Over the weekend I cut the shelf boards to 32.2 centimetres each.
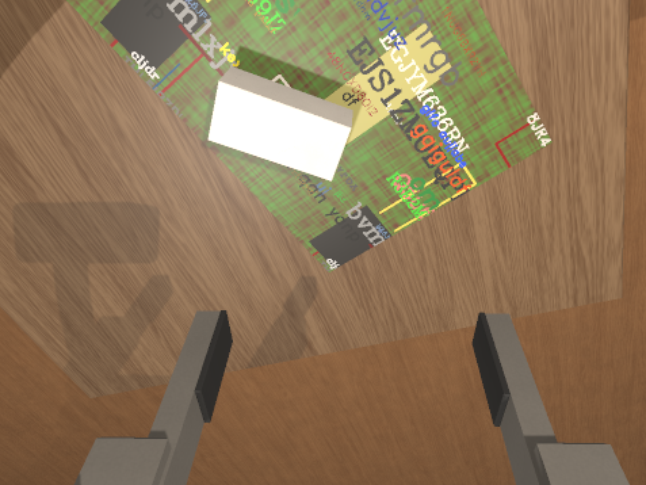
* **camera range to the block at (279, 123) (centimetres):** 32.8
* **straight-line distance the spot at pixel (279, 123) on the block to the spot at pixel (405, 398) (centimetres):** 139.9
